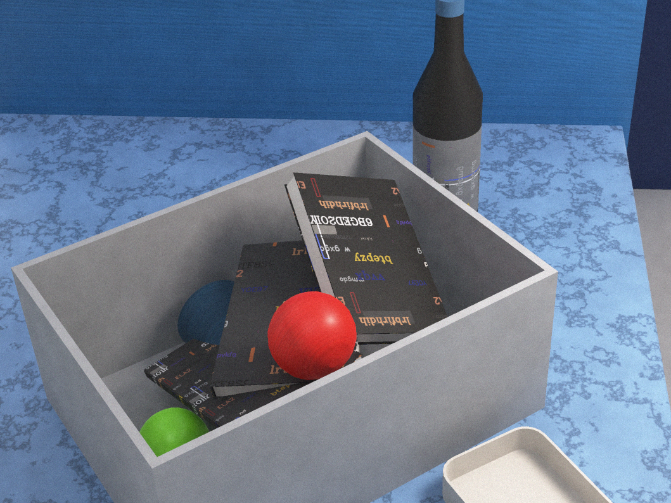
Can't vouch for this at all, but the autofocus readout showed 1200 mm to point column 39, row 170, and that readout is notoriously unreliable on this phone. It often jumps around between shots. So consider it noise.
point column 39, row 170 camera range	1491 mm
